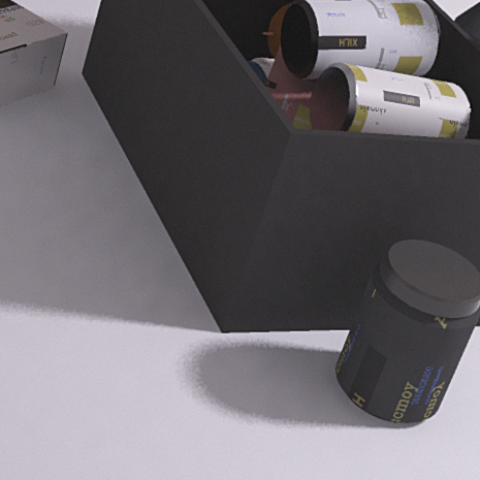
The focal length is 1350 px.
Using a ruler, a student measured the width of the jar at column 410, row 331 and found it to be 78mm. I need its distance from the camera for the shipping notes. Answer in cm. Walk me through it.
Physical size = 7.8 cm (given)
Opposite edges: (357, 310), (462, 352)
Size in pixels = sqrt((462 - 357)**2 + (352 - 310)**2) = 113 px
Depth = focal length * physical size / size in pixels = 1350 * 7.8 / 113 = 93.2 cm
